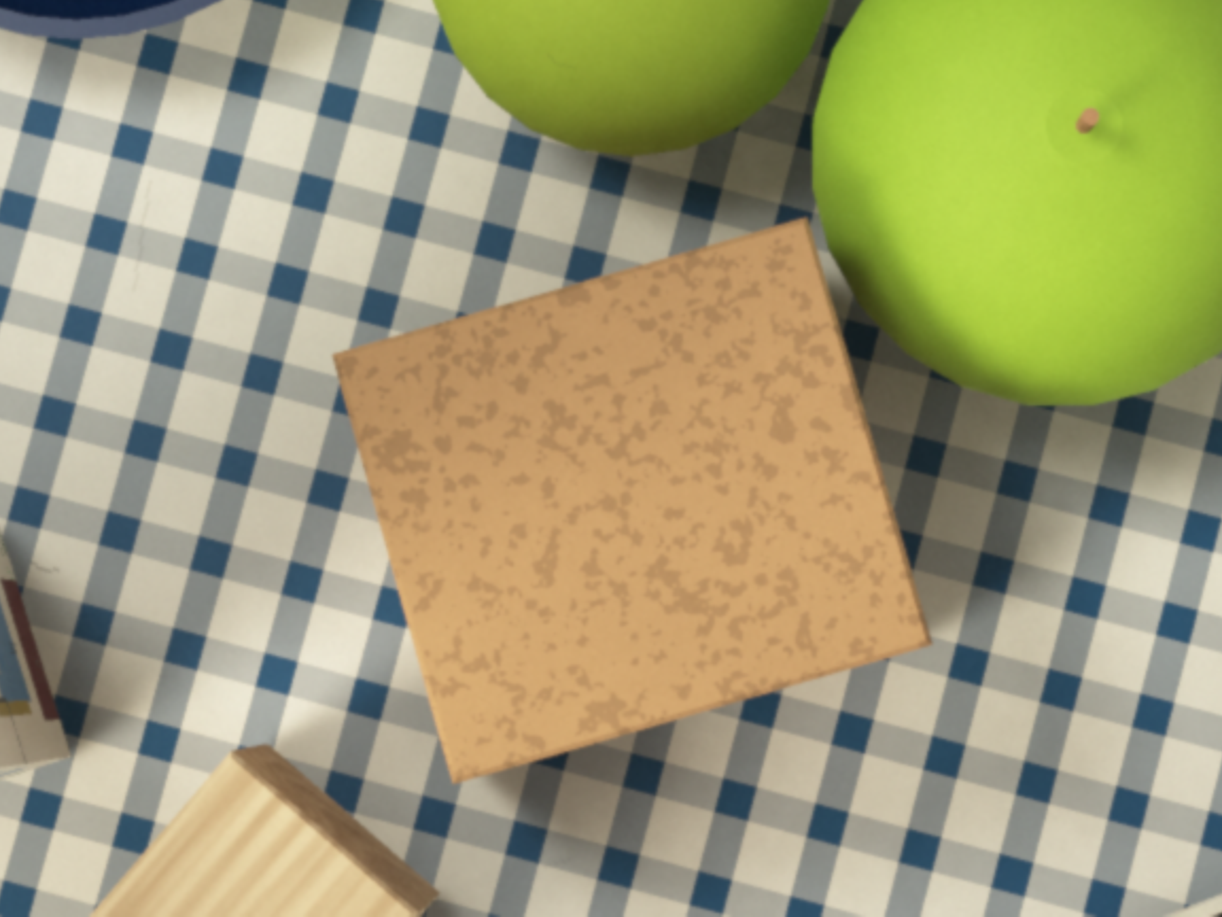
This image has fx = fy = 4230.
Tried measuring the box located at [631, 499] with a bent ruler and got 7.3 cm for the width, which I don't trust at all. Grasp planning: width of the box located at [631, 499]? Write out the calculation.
Depth: about 60.7 cm
Endpoints: (393, 569), (869, 430)
Size in the image = sqrt((869 - 393)^2 + (569 - 430)^2) = 496 px
Real size = depth * size in the image / focal length = 60.7 * 496 / 4230 = 7.1 cm
